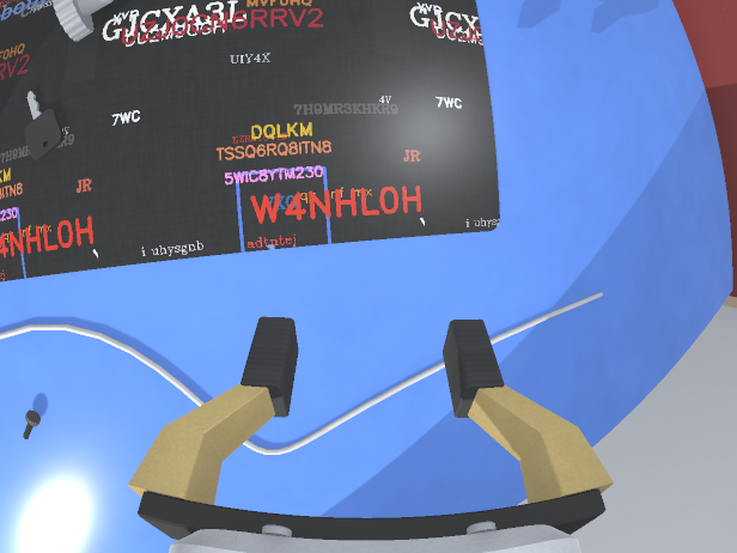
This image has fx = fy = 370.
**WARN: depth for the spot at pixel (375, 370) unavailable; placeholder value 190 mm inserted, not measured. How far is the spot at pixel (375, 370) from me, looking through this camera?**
roughly 241 mm

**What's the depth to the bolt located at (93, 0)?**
roughly 133 mm

